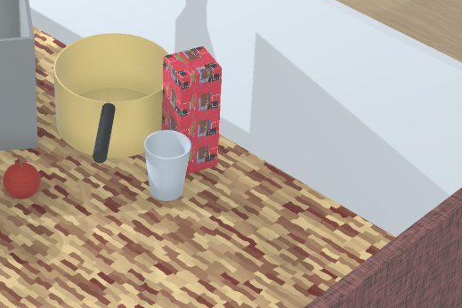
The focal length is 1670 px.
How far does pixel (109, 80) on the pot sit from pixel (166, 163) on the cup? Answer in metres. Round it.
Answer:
Approximately 0.3 m
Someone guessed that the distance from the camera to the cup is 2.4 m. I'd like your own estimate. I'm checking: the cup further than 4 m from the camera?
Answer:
Nope
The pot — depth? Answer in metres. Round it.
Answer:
Approximately 2.9 m
